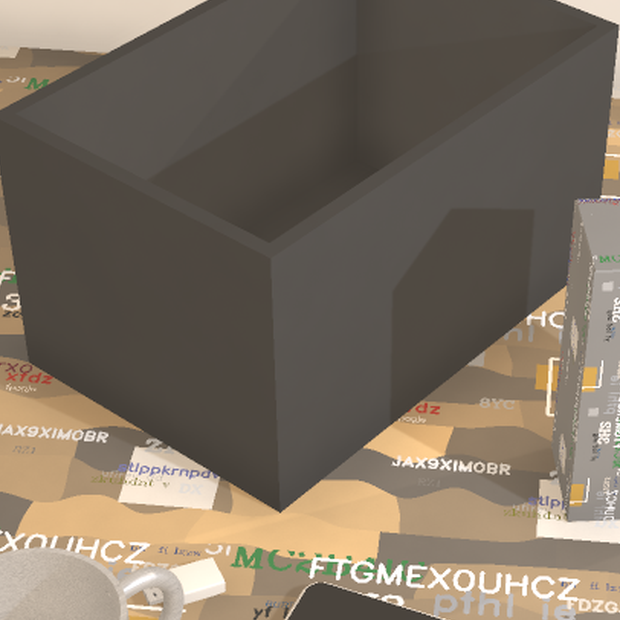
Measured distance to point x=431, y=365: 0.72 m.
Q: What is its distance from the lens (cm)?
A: The depth of point x=431, y=365 is 72cm.
